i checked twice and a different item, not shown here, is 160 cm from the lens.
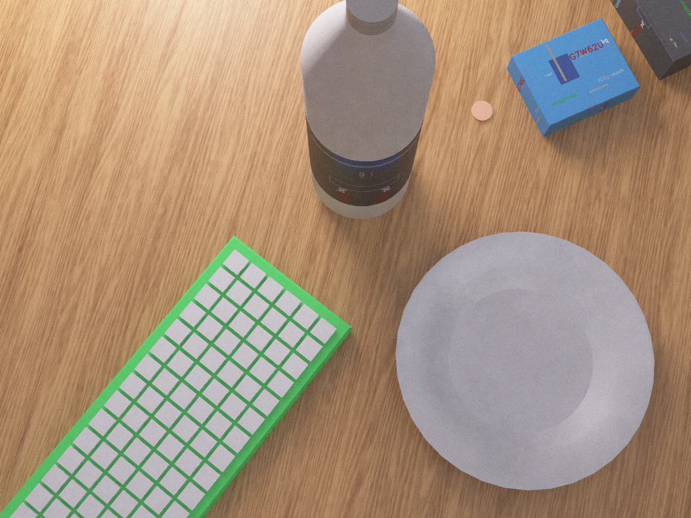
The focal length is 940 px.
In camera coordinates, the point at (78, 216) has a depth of 82.5 cm.
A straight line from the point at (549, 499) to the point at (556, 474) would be 2.9 cm long.
